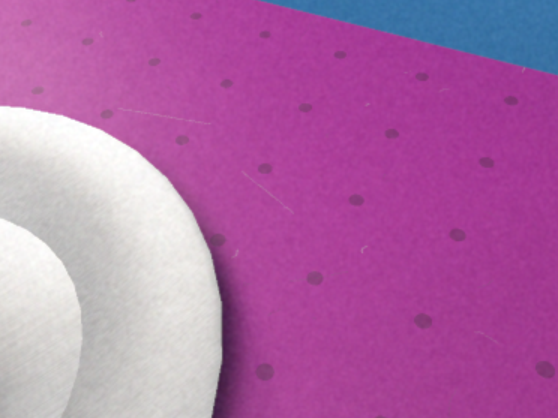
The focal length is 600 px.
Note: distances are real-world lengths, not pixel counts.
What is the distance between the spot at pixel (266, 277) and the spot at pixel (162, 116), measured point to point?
0.109m

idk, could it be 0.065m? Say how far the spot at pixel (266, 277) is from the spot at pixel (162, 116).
0.109m

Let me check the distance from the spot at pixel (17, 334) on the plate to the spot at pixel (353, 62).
0.212m

